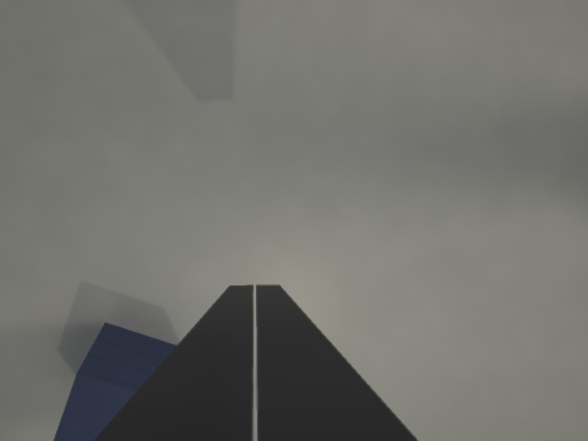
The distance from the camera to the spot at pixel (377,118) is 8.9 in.
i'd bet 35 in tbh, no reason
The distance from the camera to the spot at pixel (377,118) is 8.9 in.
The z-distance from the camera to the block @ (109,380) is 8.1 in.
